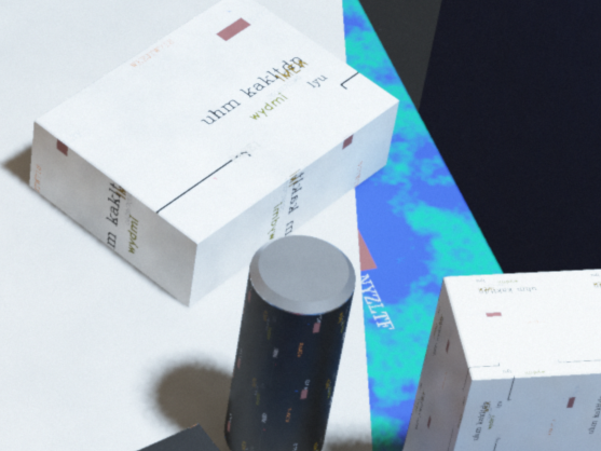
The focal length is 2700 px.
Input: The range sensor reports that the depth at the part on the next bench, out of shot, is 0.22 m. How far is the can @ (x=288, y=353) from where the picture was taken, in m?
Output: around 1.33 m
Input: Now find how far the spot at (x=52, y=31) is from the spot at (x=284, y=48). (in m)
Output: around 0.15 m
